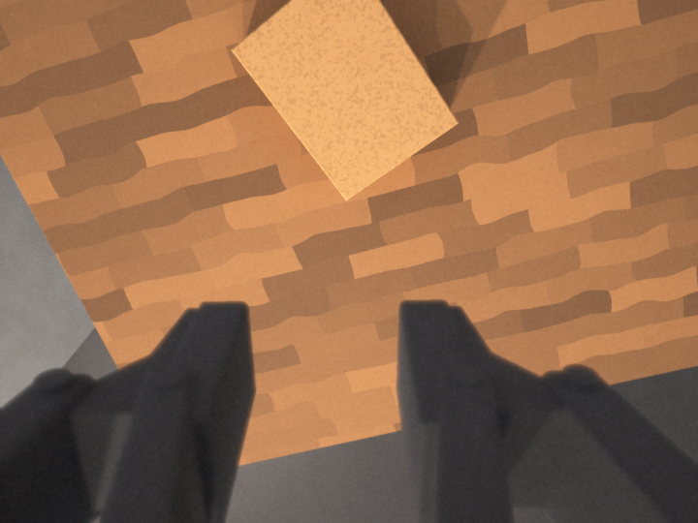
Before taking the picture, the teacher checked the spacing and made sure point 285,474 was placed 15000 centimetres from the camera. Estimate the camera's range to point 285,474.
15000 centimetres can't be right. It looks like about 151.4 centimetres.
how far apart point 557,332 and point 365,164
20.7 centimetres
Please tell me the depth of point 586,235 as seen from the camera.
39.6 centimetres
